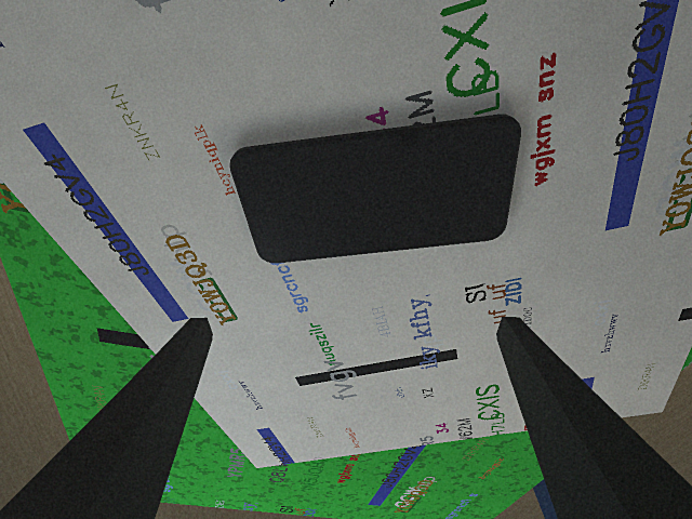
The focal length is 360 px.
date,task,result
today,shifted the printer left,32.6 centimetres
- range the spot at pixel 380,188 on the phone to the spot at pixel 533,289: 14.5 centimetres.
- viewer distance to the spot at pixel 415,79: 17.9 centimetres.
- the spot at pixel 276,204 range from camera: 21 centimetres.
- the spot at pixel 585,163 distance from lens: 20.5 centimetres.
